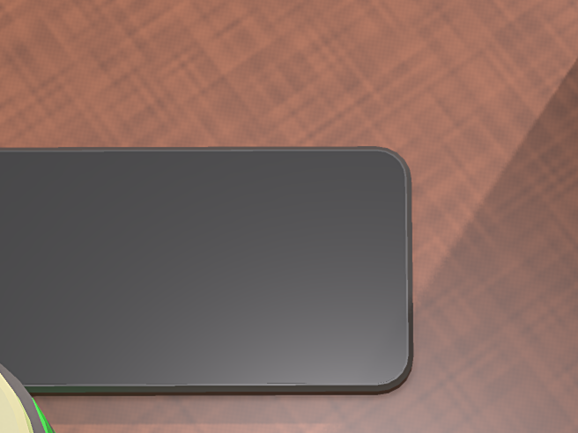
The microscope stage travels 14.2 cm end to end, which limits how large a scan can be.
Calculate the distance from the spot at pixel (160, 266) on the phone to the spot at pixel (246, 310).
2.8 cm
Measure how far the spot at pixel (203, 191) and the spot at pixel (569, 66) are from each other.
11.8 cm
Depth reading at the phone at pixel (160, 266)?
63.6 cm
